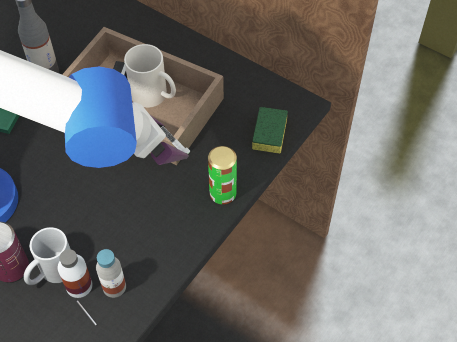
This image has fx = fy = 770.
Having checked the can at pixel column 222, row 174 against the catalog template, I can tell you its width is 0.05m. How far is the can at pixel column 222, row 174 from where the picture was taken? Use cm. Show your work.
True size ≈ 5.0 cm (given)
Edge pixels: (209, 175), (236, 175)
Size in pixels = 236 - 209 = 27 px
Distance = focal length · true size / size in pixels = 770 · 5.0 / 27 = 142.6 cm
